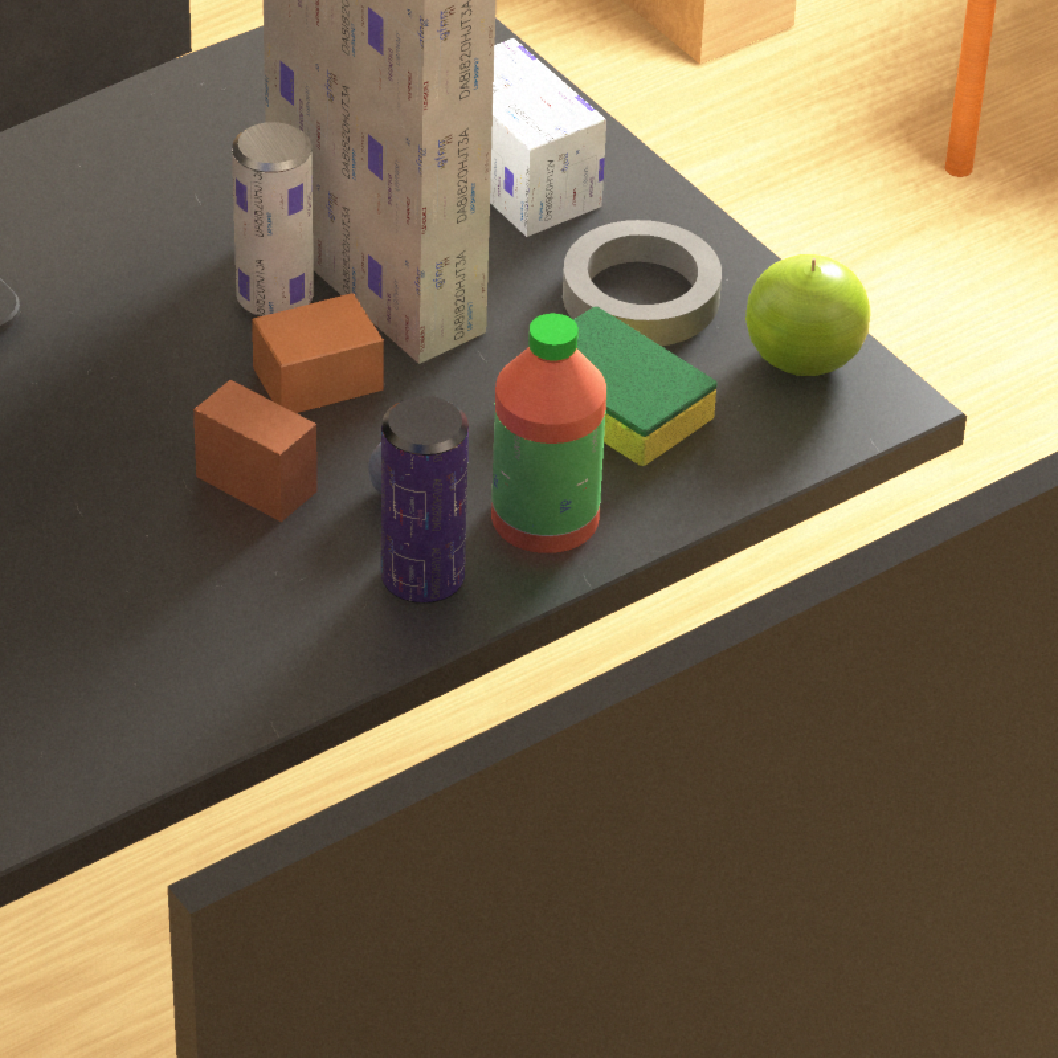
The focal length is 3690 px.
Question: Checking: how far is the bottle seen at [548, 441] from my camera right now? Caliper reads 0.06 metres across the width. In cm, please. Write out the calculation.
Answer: True size = 6.0 cm (given)
Endpoints: (495, 431), (603, 436)
Size in pixels = √((603 - 495)² + (436 - 431)²) = 108 px
Distance from the camera = focal length · true size / size in pixels = 3690 · 6.0 / 108 = 205.0 cm
